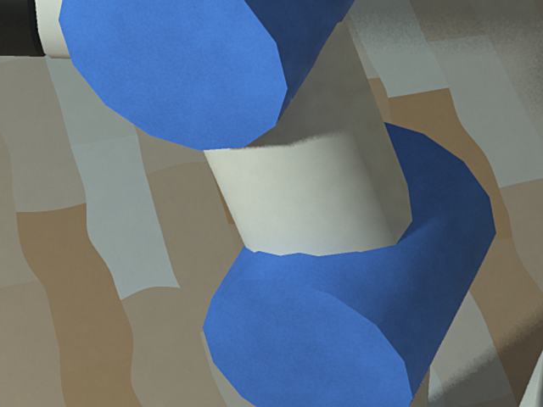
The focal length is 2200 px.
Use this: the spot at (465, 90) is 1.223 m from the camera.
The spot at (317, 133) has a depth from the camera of 0.801 m.
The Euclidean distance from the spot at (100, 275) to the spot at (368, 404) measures 0.304 m.
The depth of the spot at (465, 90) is 1.223 m.
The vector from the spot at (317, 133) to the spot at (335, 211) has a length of 0.035 m.
